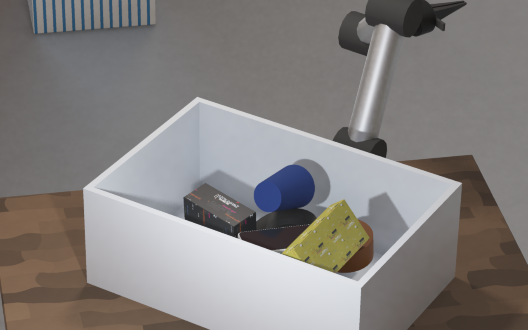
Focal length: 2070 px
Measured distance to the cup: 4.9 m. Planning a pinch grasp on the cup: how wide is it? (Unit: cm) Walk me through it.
Distance = 490.0 cm (your figure)
Edges: (273, 174), (295, 208)
Size in pixels = √((295 − 273)² + (208 − 174)²) = 40 px
Physical size = distance × size in pixels ÷ focal length = 490.0 × 40 ÷ 2070 = 9.5 cm
